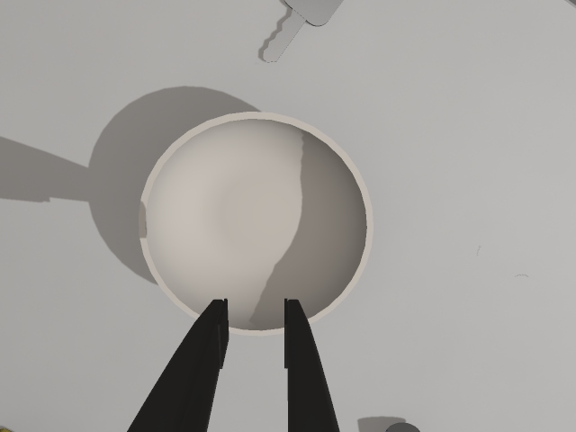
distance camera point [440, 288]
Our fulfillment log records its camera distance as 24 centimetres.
24 centimetres
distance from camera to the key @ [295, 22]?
20 centimetres
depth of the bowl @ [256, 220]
22.4 centimetres
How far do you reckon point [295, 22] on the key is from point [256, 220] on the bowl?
9.7 centimetres
